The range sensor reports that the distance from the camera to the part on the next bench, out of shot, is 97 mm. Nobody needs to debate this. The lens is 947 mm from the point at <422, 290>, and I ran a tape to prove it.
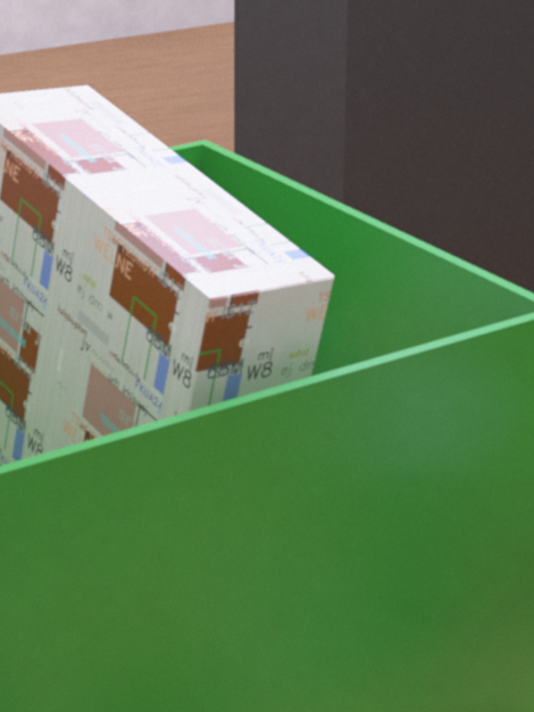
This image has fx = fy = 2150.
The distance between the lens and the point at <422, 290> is 947 mm.
